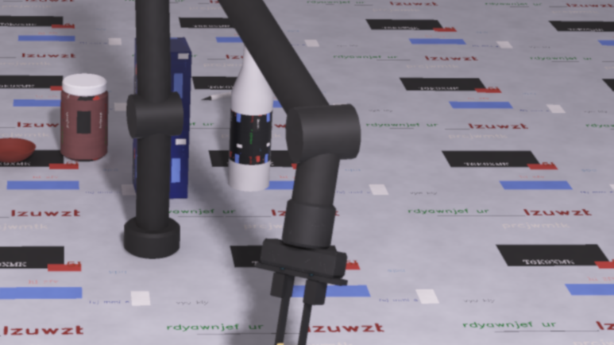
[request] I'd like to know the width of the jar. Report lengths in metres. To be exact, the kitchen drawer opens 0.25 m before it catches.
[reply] 0.07 m
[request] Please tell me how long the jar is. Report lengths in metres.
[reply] 0.13 m
